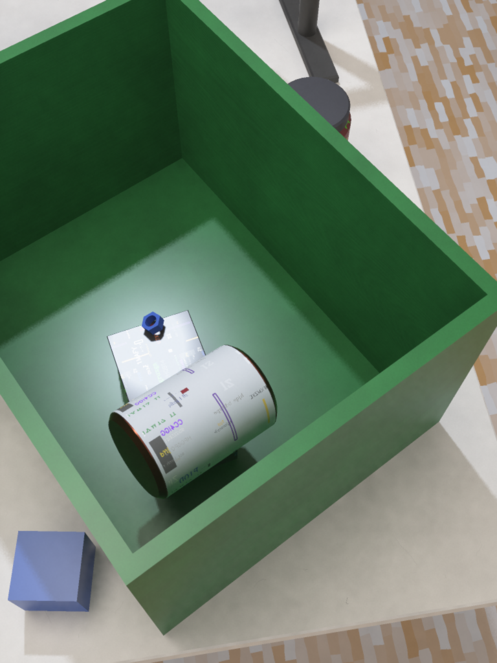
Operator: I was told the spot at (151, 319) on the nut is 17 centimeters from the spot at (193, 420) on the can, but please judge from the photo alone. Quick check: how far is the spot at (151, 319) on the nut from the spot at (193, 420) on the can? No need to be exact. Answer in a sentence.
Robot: The direct distance between the spot at (151, 319) on the nut and the spot at (193, 420) on the can works out to 14 centimeters.
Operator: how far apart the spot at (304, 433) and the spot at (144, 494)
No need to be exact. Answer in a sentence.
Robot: As the crow flies, the spot at (304, 433) to the spot at (144, 494) is 25 centimeters.
